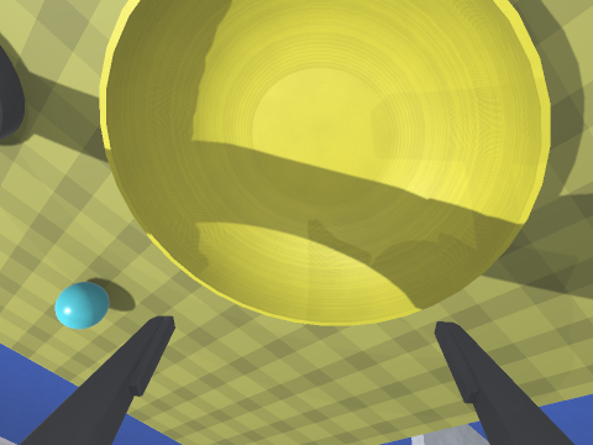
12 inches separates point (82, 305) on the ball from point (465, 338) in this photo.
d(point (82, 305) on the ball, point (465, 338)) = 12 inches.
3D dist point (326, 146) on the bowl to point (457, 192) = 3 inches.
